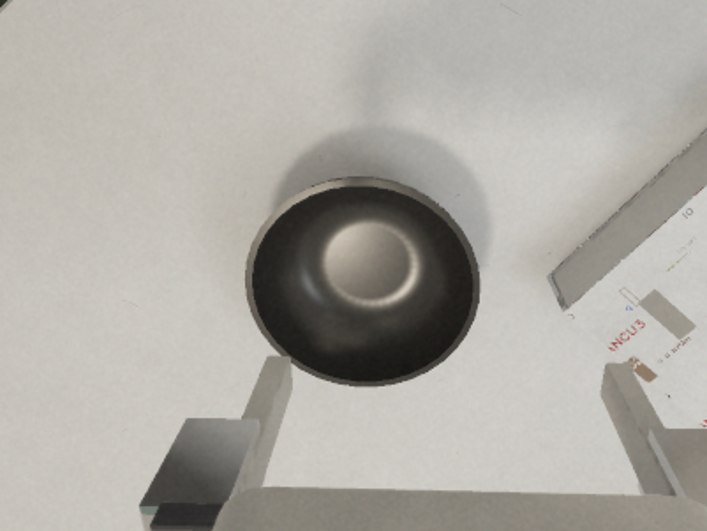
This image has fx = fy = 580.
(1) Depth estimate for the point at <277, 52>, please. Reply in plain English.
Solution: The point at <277, 52> sits about 23.5 cm away.
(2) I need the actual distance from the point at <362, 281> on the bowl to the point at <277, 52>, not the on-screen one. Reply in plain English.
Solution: That's roughly 10.8 cm.
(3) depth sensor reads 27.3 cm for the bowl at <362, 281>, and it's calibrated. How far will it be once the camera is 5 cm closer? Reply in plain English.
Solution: It works out to 22.3 cm.
